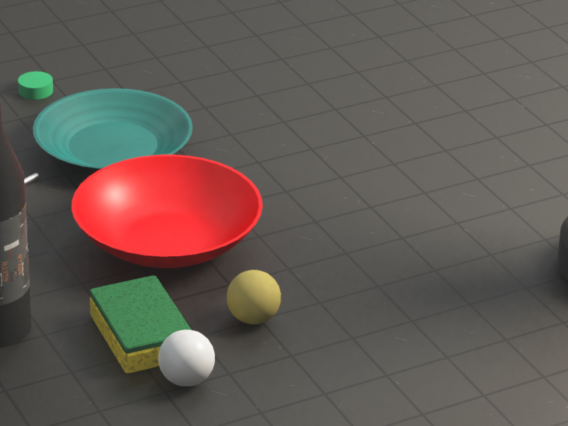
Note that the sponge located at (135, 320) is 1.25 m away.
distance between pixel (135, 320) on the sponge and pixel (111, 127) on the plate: 0.25 m.
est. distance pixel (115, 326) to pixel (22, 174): 0.1 m.
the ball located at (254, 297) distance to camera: 1.26 m.
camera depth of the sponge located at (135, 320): 1.25 m.
